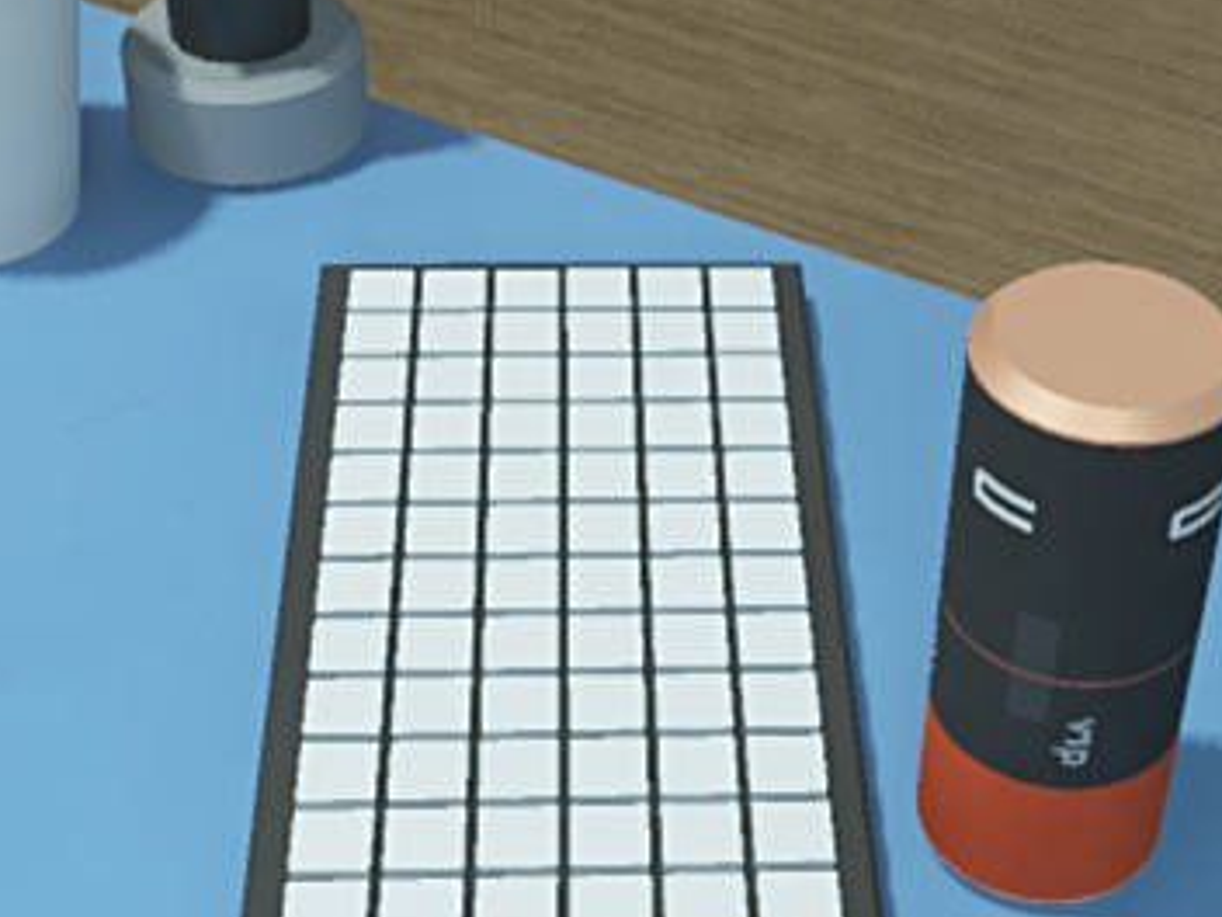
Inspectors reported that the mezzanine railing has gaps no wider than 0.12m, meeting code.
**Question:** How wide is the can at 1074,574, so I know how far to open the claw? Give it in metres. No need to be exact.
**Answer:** Looks like 0.05m.

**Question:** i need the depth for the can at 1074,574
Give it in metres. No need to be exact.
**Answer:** Estimated at 0.48m.

